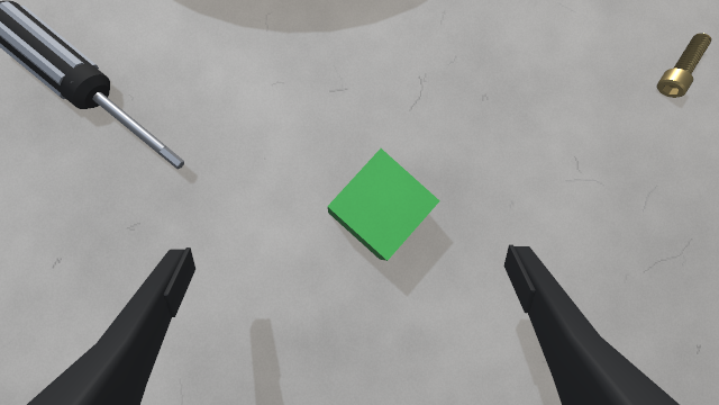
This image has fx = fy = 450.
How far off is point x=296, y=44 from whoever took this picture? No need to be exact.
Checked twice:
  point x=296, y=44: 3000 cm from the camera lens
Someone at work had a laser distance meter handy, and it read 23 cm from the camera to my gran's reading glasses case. About 21 cm, going by the photo. Is 3000 cm a typo?
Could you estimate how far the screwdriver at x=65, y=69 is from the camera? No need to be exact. about 18 cm
